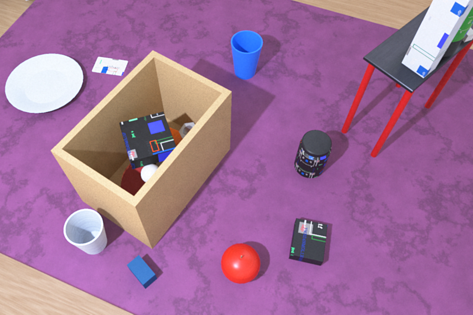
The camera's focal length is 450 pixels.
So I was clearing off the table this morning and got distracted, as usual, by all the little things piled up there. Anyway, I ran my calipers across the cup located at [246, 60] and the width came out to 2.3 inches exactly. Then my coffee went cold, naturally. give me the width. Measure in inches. 2.3 inches
